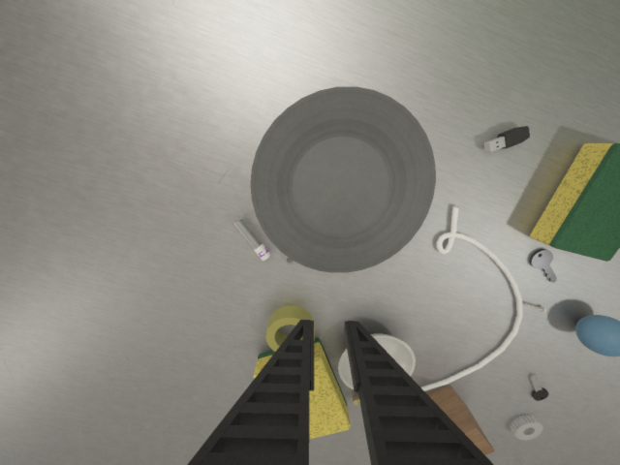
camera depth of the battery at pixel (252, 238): 223 millimeters.
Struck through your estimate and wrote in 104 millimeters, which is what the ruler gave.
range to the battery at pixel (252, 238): 104 millimeters.
